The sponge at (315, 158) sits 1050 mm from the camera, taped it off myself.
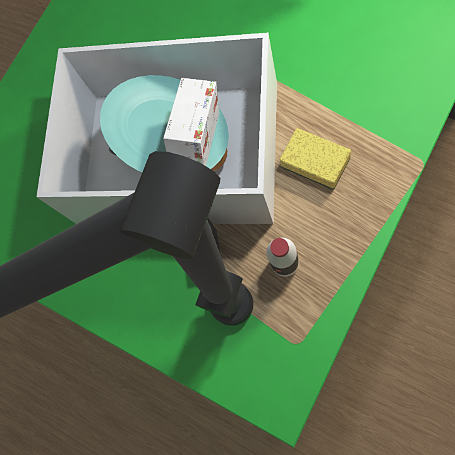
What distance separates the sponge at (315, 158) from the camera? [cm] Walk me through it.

Depth ≈ 105.0 cm (given)
There's nothing to calculate: the depth is 105.0 cm.
